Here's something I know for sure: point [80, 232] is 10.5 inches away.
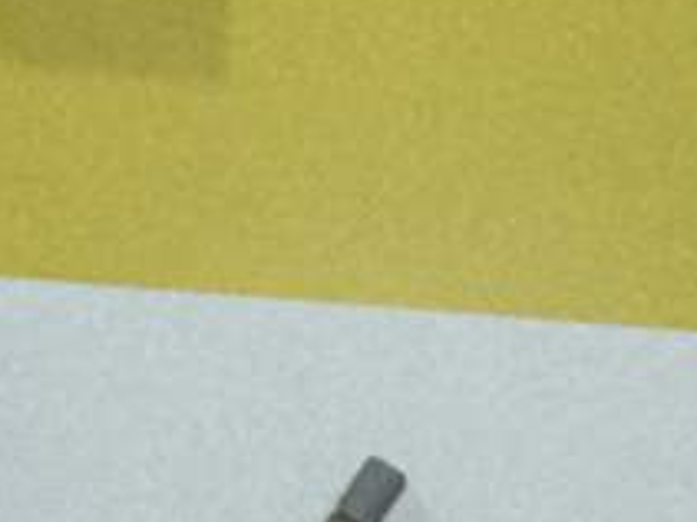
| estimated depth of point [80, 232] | 10.5 inches |
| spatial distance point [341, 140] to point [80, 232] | 2.1 inches |
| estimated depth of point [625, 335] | 10 inches |
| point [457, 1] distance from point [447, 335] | 2.4 inches |
